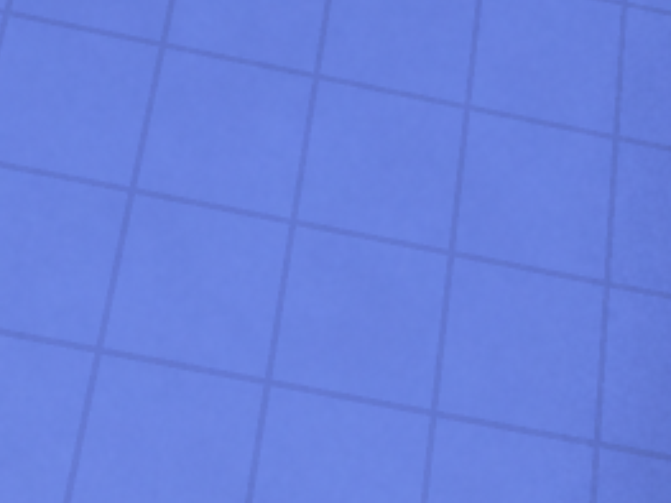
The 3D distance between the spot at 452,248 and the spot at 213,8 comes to 13 cm.
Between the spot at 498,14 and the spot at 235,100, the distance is 11 cm.
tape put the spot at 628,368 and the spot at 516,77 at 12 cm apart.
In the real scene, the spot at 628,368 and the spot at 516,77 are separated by 12 cm, point to point.
